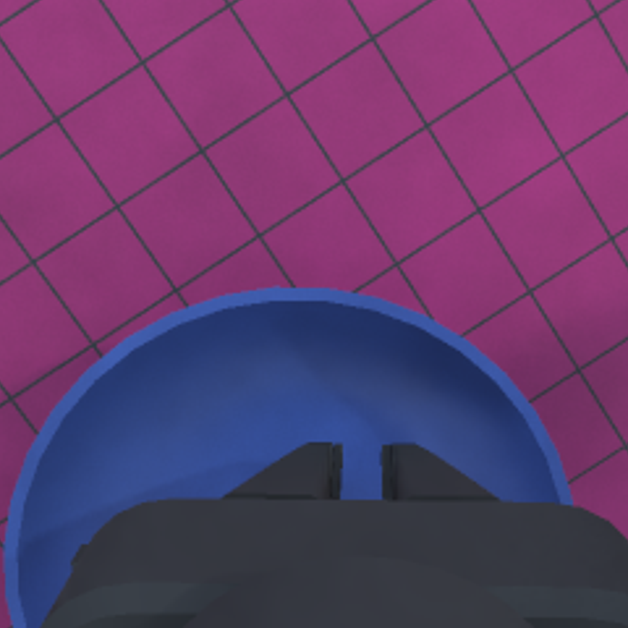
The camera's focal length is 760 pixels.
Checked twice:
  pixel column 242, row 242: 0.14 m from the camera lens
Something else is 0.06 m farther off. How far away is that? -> Going by the figure you gave, it's 0.2 m.
